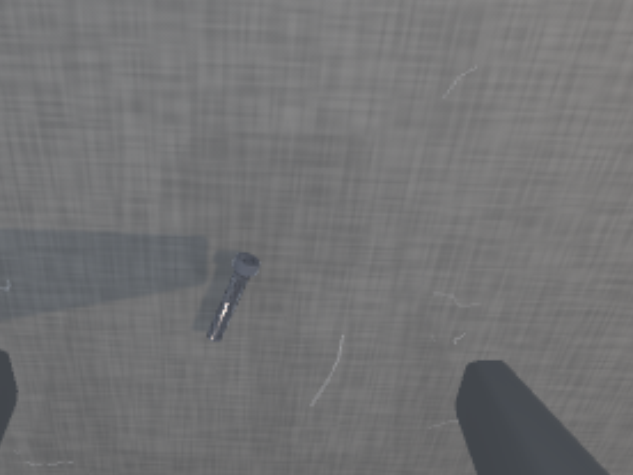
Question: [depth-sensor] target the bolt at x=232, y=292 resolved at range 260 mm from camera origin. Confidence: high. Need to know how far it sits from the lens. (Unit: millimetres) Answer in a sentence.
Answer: It's 260 mm away.

